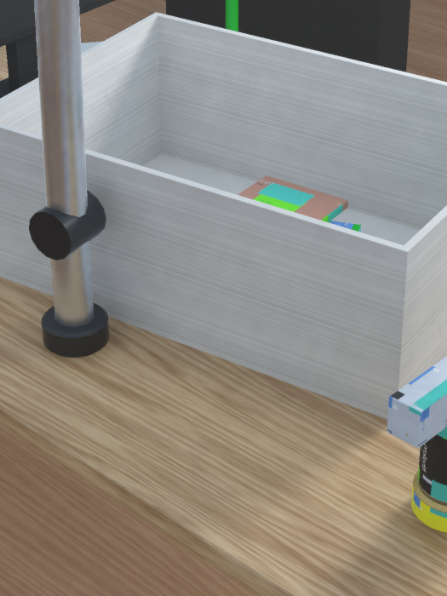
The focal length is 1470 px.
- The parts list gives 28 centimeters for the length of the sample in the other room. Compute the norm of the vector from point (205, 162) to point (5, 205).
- 41 centimeters
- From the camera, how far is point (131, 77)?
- 205 centimeters
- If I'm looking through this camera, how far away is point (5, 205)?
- 183 centimeters
